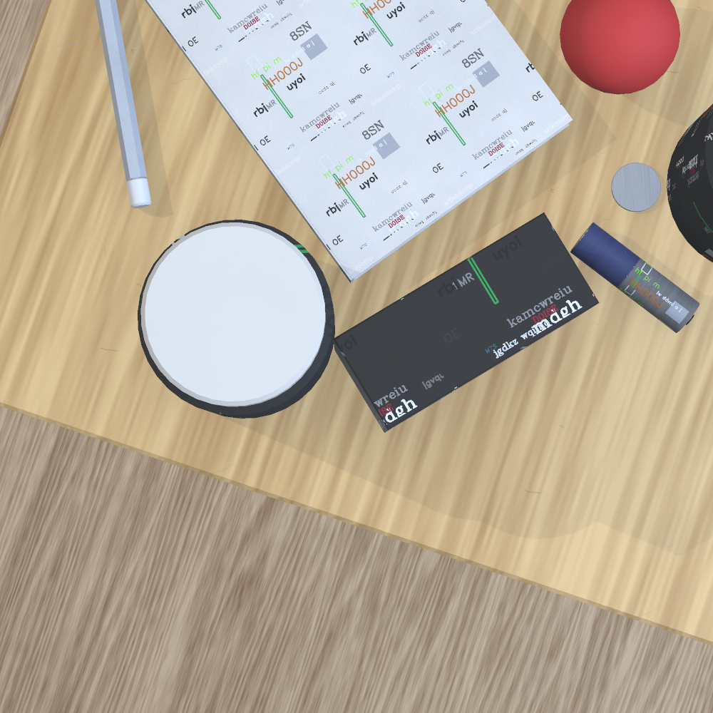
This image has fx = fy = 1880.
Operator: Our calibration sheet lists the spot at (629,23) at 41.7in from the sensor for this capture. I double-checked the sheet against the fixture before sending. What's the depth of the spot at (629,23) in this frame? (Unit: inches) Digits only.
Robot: 41.7
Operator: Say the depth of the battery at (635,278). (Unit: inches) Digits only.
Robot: 43.3
